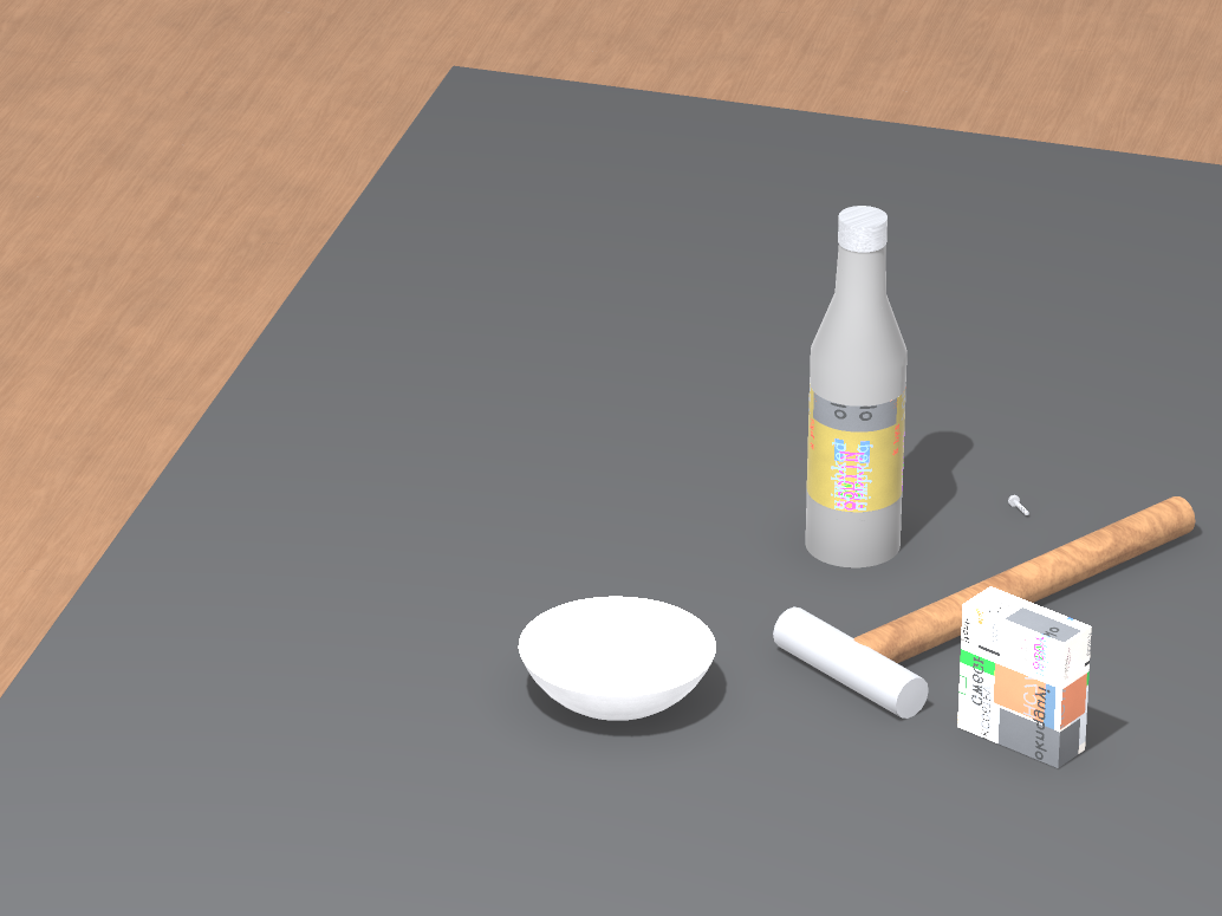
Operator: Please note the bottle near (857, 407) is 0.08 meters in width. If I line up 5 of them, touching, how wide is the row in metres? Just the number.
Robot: 0.4
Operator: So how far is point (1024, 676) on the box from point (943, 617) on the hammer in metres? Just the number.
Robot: 0.18
